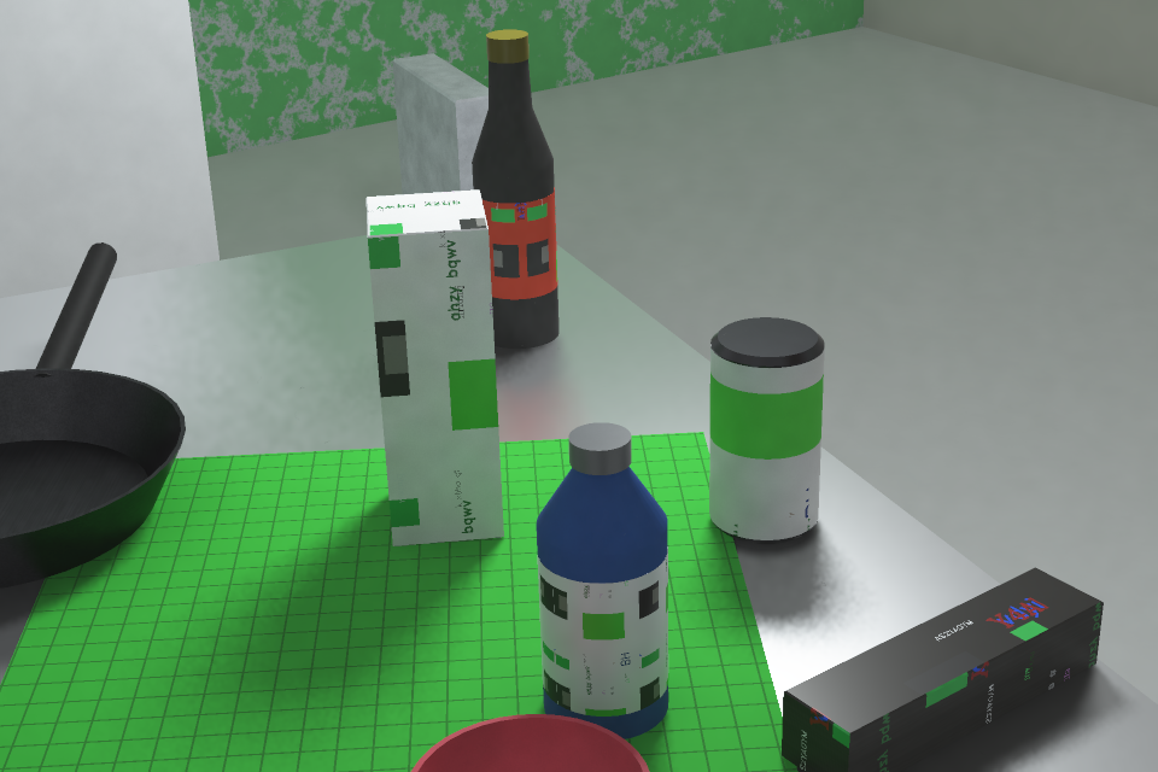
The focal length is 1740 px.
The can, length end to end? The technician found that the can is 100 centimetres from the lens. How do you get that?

Depth = 100.0 cm (from the question)
Opposite edges: (765, 543), (768, 317)
Size in pixels = √((768 − 765)² + (543 − 317)²) = 226 px
Physical size = depth × size in pixels ÷ focal length = 100.0 × 226 ÷ 1740 = 13.0 cm
